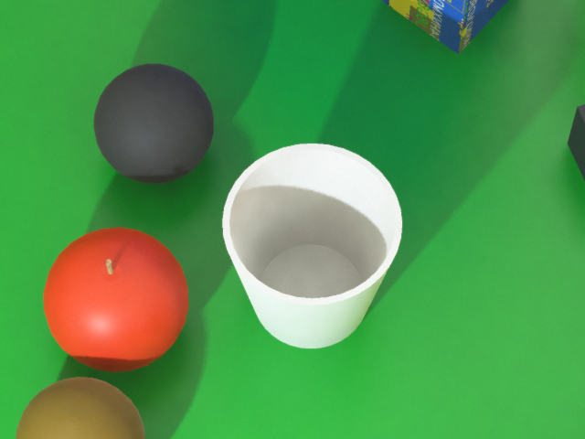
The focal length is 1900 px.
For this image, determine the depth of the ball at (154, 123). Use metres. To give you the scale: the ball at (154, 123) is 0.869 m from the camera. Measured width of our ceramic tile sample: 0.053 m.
0.869 m.

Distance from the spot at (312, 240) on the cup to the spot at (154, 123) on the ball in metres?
~0.093 m.

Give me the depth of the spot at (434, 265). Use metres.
~0.896 m.

